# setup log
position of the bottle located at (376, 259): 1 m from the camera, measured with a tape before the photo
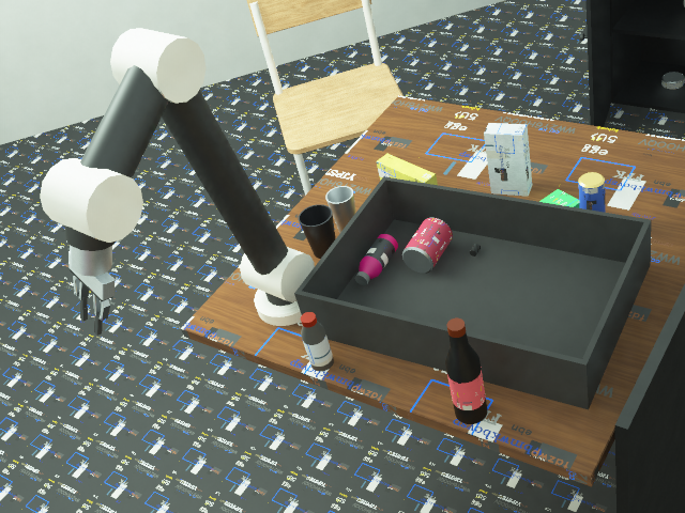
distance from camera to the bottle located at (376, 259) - 1 m
